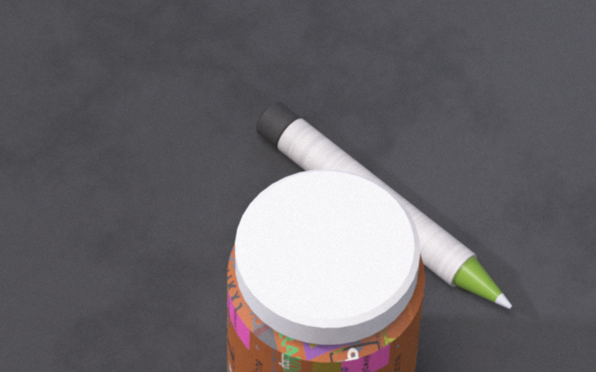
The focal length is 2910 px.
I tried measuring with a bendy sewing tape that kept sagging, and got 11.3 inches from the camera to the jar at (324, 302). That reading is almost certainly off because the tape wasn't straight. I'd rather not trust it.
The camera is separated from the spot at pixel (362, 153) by 41.9 inches.
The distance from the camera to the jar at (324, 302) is 36 inches.
